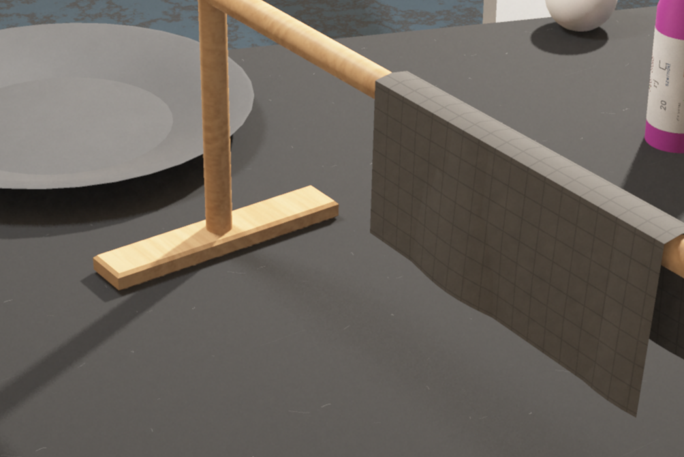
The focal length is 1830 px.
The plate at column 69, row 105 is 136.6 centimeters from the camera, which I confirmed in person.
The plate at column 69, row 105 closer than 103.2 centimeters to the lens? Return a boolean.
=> false
